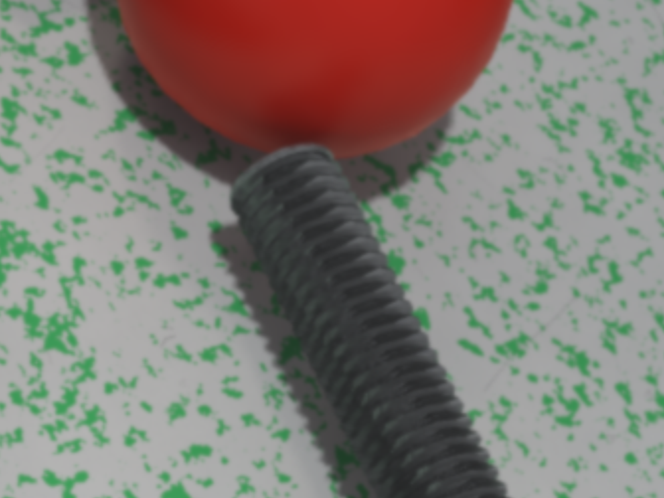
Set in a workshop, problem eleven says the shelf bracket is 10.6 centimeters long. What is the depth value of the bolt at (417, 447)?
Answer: 46.2 centimeters
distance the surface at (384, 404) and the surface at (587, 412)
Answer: 6.3 centimeters
